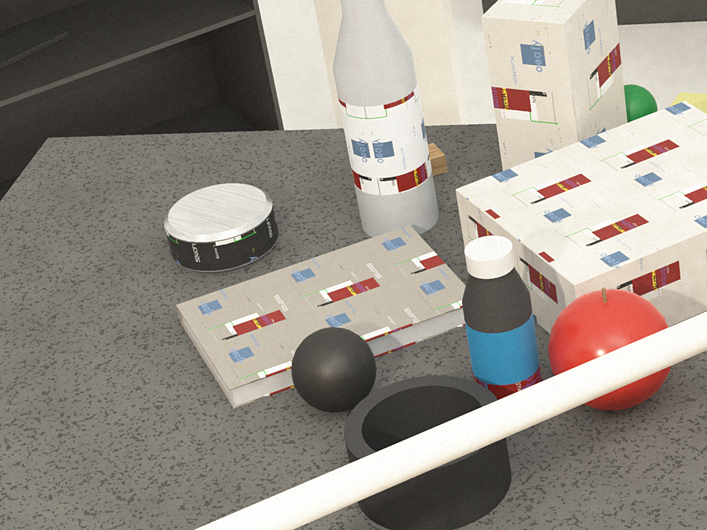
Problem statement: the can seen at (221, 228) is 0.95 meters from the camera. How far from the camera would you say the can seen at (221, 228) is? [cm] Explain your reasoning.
Distance from the camera ≈ 95.0 cm (given)
So the depth is 95.0 cm.
